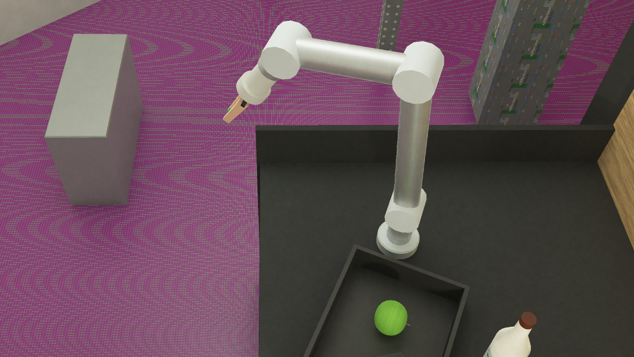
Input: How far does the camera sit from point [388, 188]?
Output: It's 1.87 meters away.
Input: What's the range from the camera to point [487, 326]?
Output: 1.61 meters from the camera.
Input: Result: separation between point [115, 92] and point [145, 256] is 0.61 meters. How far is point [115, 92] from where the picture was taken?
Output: 2.4 meters.
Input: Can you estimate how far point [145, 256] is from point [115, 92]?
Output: 0.61 meters, going by the figure you gave.
